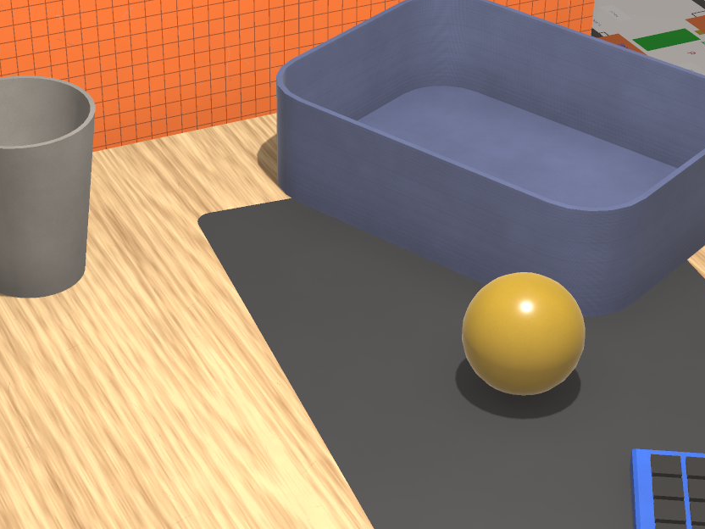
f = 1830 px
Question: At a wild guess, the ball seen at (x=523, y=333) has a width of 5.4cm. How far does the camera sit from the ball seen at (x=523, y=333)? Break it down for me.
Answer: Actual span ≈ 7.0 cm
Opposite edges: (462, 333), (585, 333)
Apparent span = 585 − 462 = 123 px
Distance from the camera = focal length × actual span / apparent span = 1830 × 7.0 / 123 = 104.1 cm
